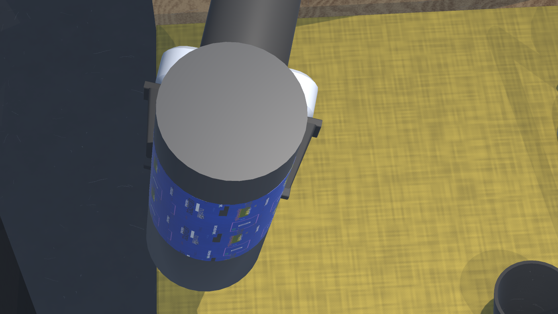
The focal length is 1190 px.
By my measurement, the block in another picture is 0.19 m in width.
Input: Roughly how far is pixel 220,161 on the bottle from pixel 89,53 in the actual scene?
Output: Around 1.58 m
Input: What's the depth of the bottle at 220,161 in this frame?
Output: Around 0.672 m
